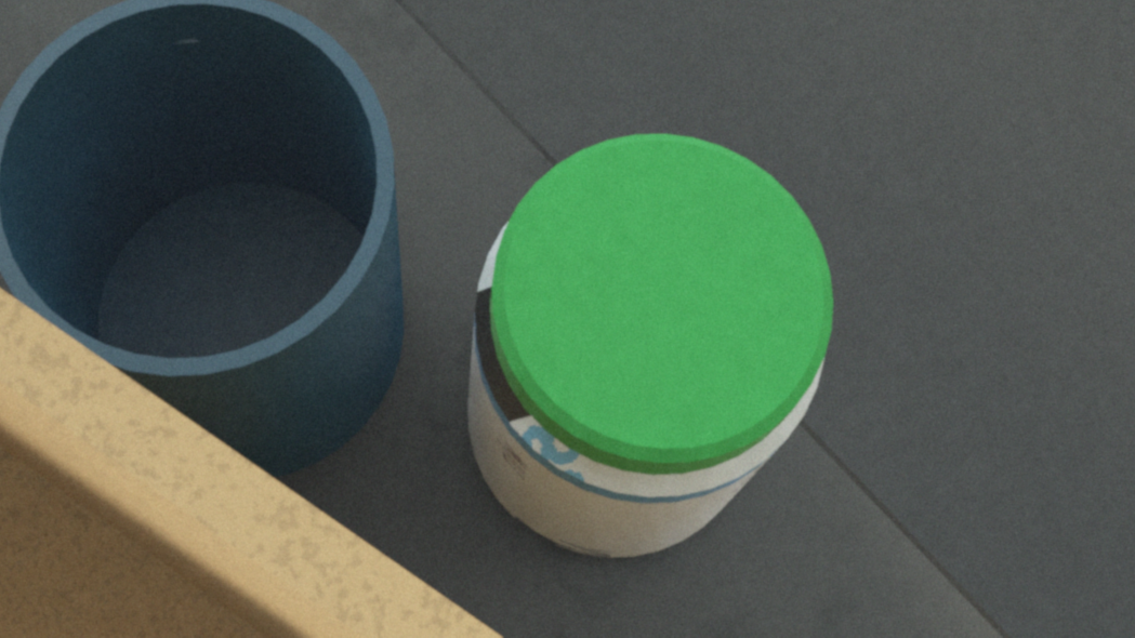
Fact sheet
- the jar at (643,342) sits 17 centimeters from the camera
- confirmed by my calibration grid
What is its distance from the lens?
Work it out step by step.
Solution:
Depth ~ 17.0 cm (from the question)
There's nothing to calculate: the depth is 17.0 cm.
